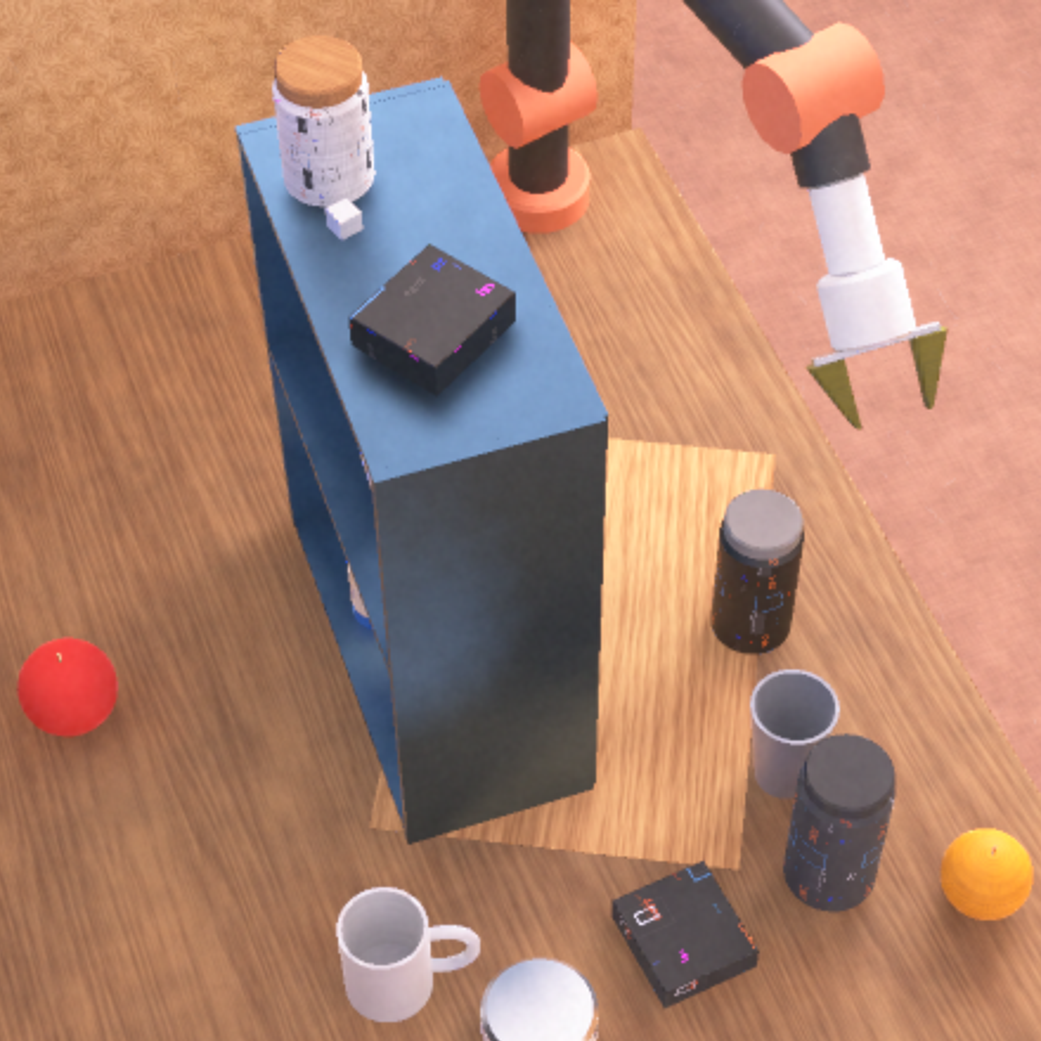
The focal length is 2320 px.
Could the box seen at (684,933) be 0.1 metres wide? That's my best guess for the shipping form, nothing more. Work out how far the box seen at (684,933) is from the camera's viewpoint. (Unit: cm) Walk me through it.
Actual size ≈ 8.3 cm
Edge pixels: (637, 960), (731, 906)
Apparent size = √((731 - 637)² + (960 - 906)²) = 108 px
Depth = focal length × actual size / apparent size = 2320 × 8.3 / 108 = 178.3 cm
